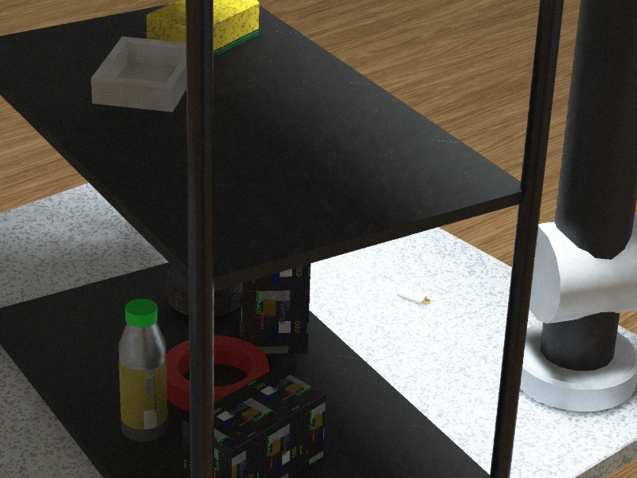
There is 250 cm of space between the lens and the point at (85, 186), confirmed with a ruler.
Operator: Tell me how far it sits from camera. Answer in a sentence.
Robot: No need to estimate: it's 250 cm.
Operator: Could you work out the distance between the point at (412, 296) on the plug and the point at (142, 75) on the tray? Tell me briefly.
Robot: 55 cm
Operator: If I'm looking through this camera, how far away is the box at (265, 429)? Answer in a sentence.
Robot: The camera is 180 cm from the box at (265, 429).
